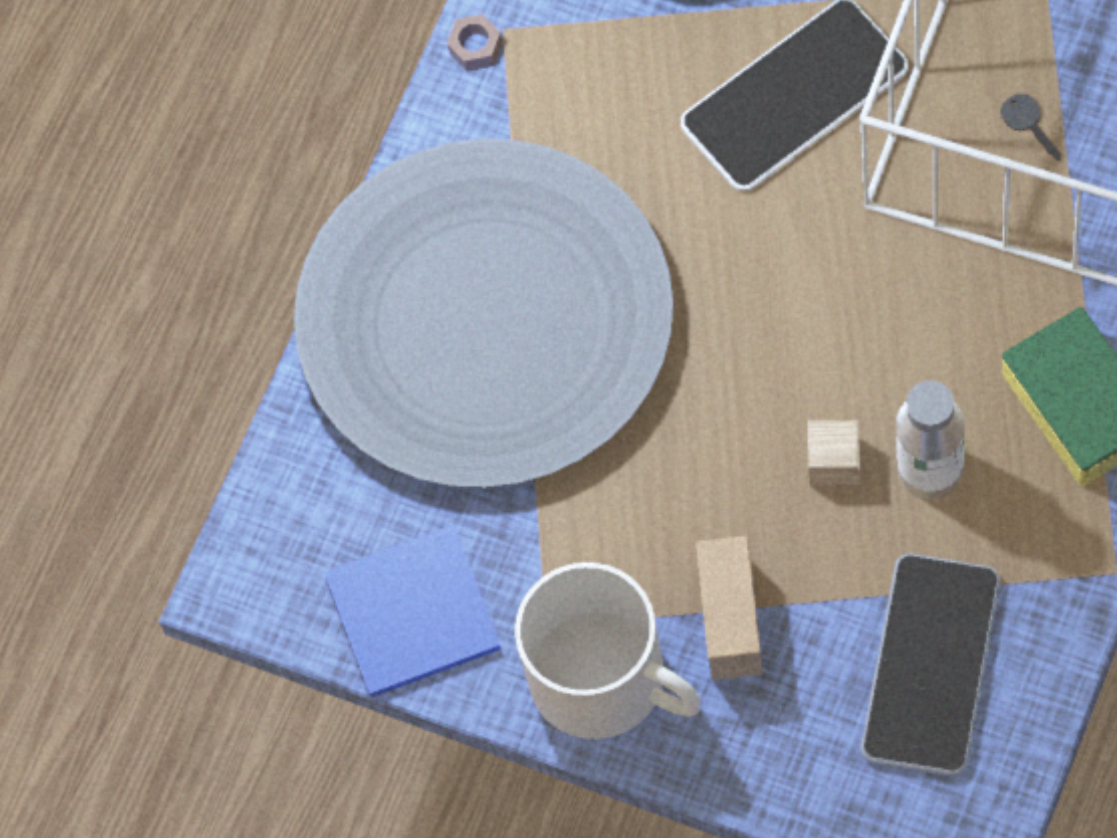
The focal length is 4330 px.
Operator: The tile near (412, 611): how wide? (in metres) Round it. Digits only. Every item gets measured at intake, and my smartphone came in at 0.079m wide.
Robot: 0.1
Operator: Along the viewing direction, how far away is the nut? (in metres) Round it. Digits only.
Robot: 2.9
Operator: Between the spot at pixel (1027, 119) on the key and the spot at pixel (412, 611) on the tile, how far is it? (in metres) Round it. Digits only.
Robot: 0.5
